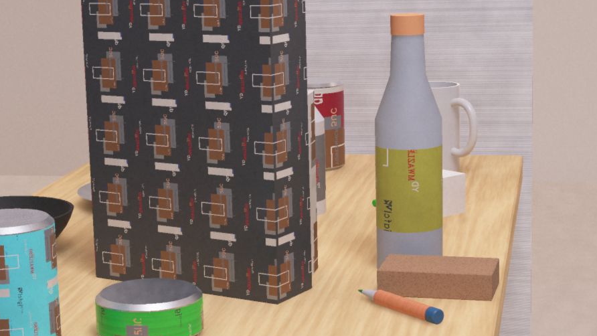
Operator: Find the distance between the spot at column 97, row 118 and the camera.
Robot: 4.2 ft
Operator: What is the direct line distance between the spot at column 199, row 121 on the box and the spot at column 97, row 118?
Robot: 0.4 ft
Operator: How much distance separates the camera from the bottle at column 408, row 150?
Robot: 4.1 ft
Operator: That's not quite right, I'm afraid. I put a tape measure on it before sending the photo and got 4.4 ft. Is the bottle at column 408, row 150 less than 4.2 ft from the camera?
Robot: no
